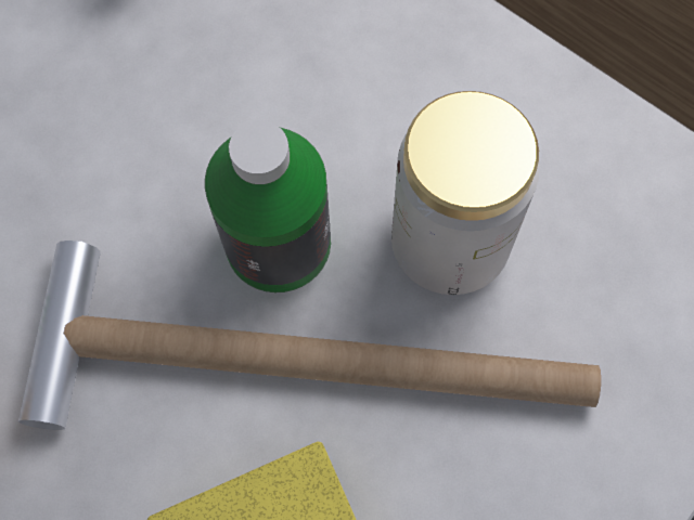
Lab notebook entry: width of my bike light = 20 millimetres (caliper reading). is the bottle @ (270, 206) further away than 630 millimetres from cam No
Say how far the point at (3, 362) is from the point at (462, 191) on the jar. About 302 millimetres
